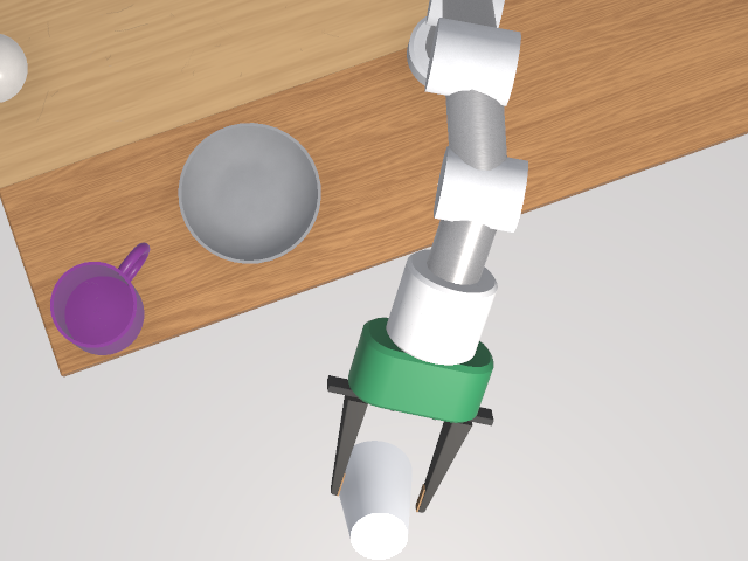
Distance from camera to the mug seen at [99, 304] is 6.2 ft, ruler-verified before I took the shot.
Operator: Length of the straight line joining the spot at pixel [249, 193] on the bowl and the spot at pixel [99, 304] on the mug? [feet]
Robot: 0.7 ft.
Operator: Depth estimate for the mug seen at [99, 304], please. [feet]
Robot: 6.2 ft.
